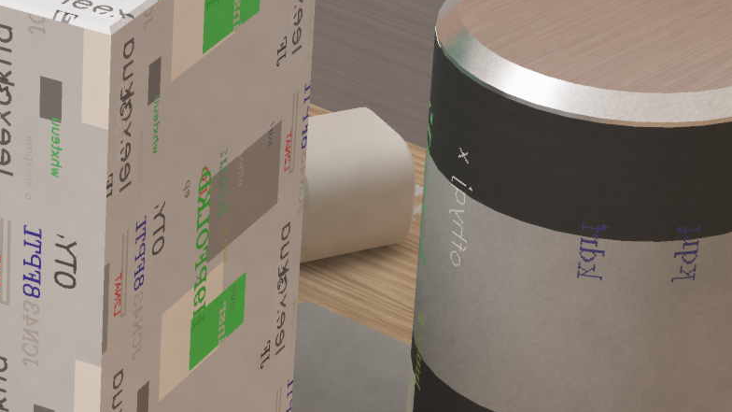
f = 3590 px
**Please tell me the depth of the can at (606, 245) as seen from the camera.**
approx. 67.3 cm

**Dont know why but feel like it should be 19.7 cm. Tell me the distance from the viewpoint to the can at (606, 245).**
approx. 67.3 cm

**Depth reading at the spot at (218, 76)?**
approx. 55.7 cm

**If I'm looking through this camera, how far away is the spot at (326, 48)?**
approx. 116.2 cm

